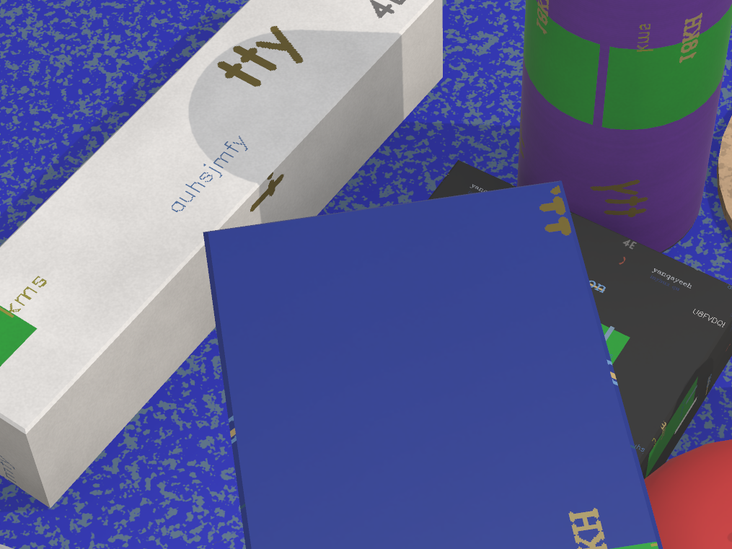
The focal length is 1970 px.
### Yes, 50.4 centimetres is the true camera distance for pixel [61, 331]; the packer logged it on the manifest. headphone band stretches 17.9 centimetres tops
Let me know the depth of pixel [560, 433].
about 29 centimetres

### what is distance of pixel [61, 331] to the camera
50.4 centimetres

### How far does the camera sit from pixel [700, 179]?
about 54.3 centimetres

